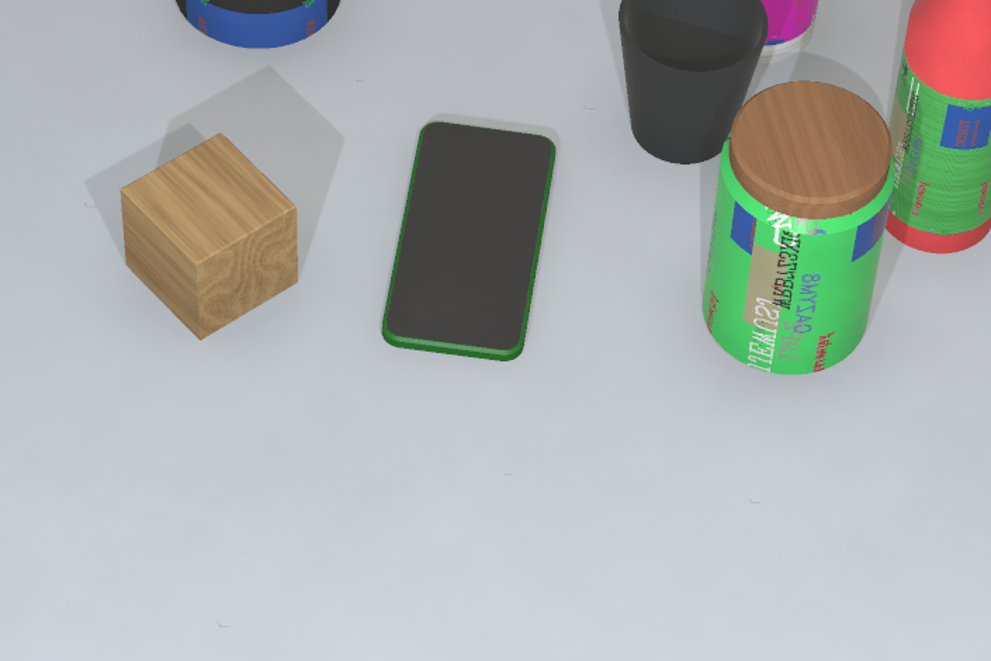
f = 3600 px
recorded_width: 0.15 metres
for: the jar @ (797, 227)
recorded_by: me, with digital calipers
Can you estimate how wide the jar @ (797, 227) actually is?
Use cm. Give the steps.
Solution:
Physical span = 15.0 cm (as stated)
So the width is 15.0 cm.
